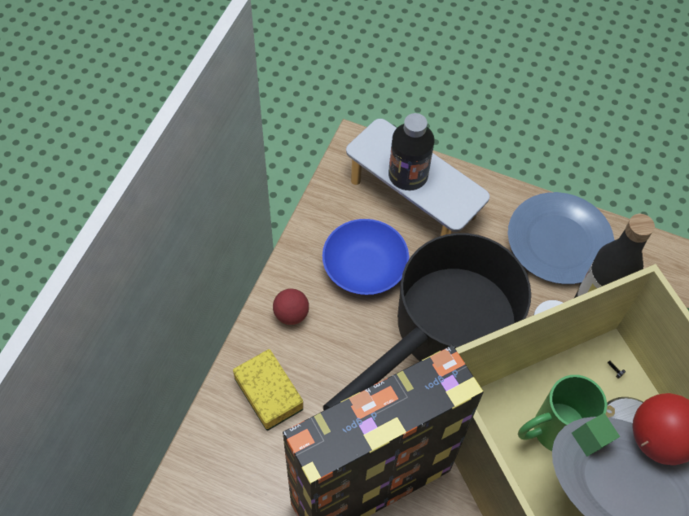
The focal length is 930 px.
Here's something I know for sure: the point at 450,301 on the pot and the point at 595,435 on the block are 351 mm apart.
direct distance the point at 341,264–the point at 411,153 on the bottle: 218 mm
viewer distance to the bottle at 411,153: 1375 mm
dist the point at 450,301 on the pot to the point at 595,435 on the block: 351 mm
